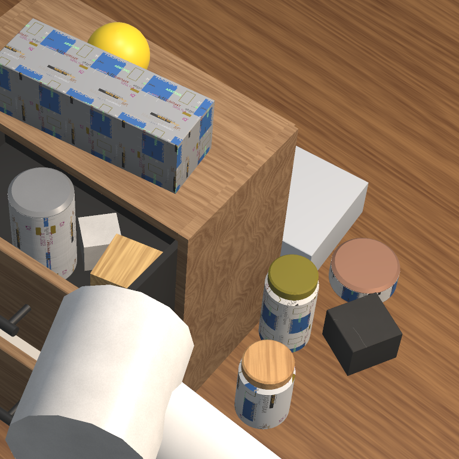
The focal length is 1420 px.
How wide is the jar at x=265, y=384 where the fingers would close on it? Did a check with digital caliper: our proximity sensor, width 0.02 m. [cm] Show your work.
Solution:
Distance ≈ 156.2 cm
Edges: (237, 381), (292, 387)
Span in pixels = sqrt((292 - 237)^2 + (387 - 381)^2) = 55 px
True span = distance * span in pixels / focal length = 156.2 * 55 / 1420 = 6.0 cm
